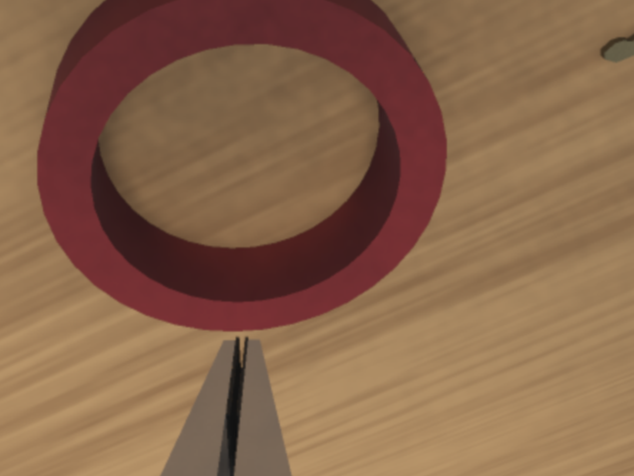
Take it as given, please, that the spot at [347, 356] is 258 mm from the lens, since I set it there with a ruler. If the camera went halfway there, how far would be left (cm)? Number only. 12.9
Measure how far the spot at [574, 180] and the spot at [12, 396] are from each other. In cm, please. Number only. 20.1
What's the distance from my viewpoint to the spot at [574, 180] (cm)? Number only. 22.3
